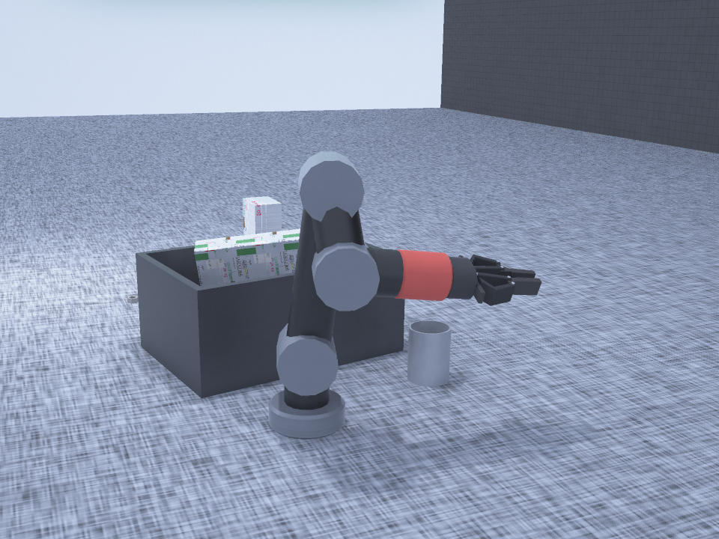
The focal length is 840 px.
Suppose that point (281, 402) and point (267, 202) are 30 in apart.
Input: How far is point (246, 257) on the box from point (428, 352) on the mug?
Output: approximately 13.4 in
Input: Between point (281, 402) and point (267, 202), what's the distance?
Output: 30 in
